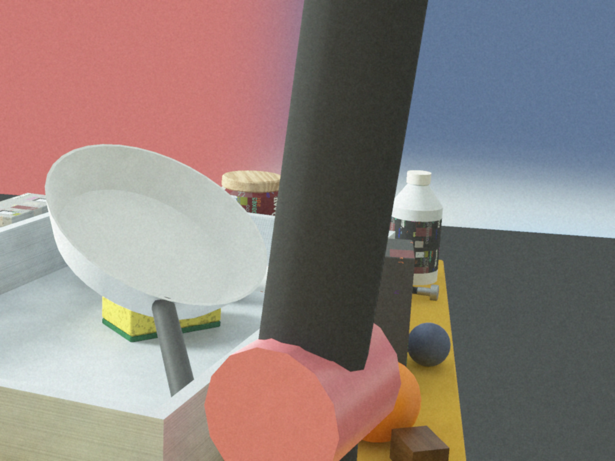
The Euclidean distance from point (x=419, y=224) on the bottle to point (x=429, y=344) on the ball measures 30.3 centimetres.
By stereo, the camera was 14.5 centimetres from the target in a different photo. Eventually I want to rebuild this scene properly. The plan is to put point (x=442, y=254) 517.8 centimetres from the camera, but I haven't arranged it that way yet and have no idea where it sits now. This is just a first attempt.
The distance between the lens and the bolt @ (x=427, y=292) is 118.7 centimetres.
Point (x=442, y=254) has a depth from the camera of 487.4 centimetres.
